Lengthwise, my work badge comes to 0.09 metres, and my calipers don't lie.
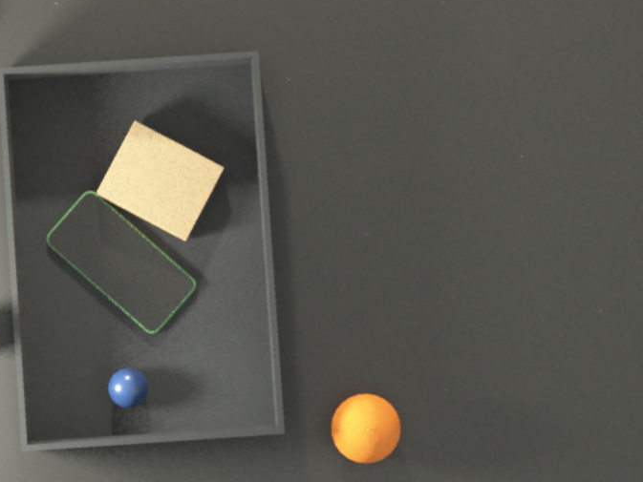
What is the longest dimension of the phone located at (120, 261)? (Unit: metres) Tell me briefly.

My estimate is 0.15 metres.

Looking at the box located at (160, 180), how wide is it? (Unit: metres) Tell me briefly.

It measures about 0.1 metres.

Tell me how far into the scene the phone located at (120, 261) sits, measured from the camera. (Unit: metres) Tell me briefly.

It's about 2.76 metres away.

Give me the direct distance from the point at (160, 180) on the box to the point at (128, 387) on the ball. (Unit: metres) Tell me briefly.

My estimate is 0.21 metres.

